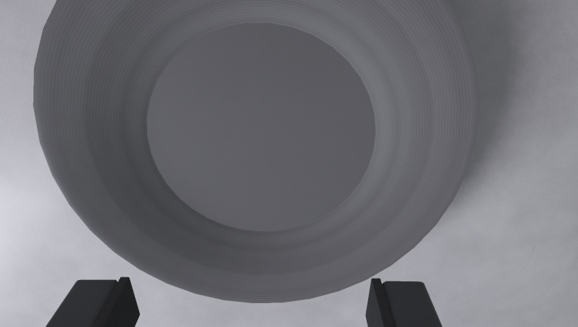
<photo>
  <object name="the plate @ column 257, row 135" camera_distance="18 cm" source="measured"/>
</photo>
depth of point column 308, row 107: 17.4 cm
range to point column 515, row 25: 16.1 cm
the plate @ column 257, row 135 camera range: 18 cm
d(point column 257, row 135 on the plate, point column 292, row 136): 1.8 cm
